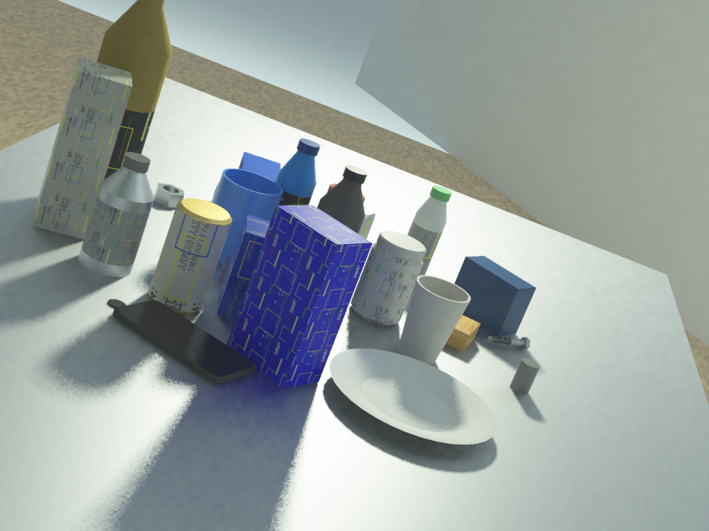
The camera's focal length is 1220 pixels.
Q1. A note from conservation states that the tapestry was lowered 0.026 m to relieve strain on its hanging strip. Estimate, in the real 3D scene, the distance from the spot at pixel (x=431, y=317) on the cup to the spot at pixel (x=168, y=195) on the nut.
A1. Straight line: 0.451 m.

